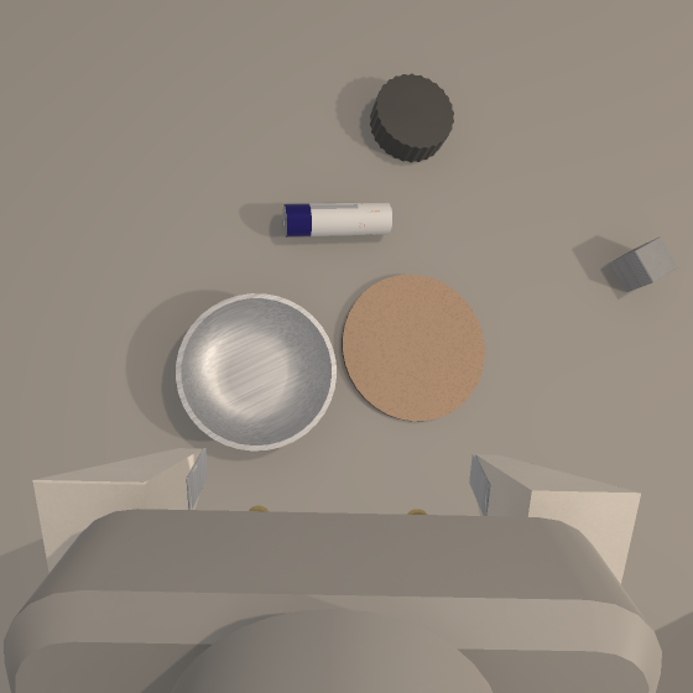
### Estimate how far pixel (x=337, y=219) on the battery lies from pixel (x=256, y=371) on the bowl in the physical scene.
About 109 millimetres, straight-line.

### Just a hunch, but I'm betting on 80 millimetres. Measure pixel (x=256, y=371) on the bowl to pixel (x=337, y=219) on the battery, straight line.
They're about 109 millimetres apart.

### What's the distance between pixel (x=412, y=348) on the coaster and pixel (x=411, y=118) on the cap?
160 millimetres

